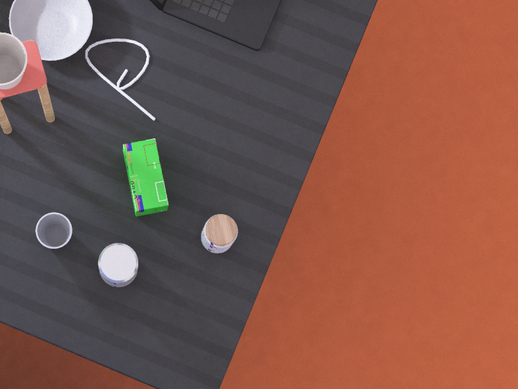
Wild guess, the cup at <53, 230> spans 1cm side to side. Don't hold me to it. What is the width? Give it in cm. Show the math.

Depth ~ 262.4 cm
Edges: (36, 230), (72, 230)
Size in pixels = 72 - 36 = 36 px
Focal length ~ 1380 px
Actual size = depth * size in pixels / focal length = 262.4 * 36 / 1380 = 6.8 cm
